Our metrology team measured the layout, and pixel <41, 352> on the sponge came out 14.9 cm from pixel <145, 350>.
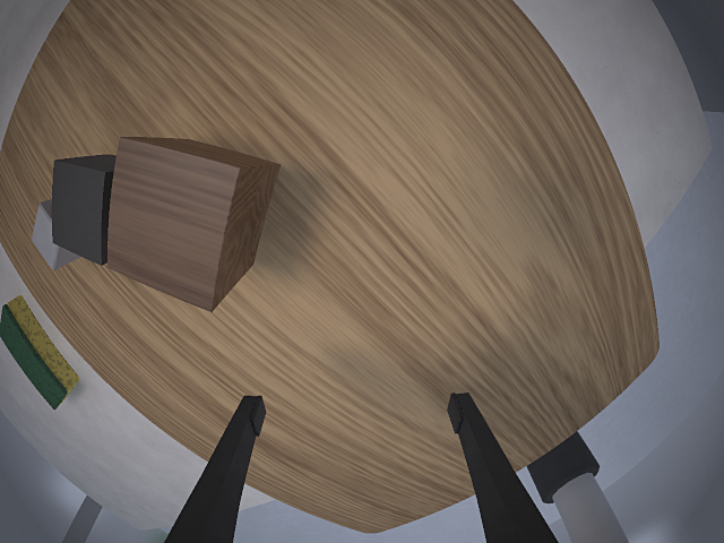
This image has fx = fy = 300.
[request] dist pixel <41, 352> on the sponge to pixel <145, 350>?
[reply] 14.9 cm.
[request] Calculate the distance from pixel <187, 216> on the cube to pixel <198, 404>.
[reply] 17.6 cm.
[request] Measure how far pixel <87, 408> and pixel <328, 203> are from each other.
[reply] 35.5 cm.
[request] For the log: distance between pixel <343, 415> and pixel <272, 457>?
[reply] 9 cm.
